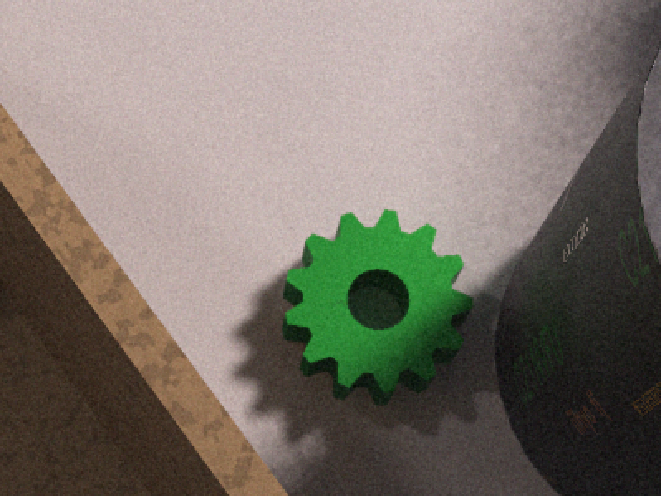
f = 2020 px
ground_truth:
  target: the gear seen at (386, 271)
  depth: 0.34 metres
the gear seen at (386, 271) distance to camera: 0.34 metres
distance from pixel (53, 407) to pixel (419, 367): 0.06 metres
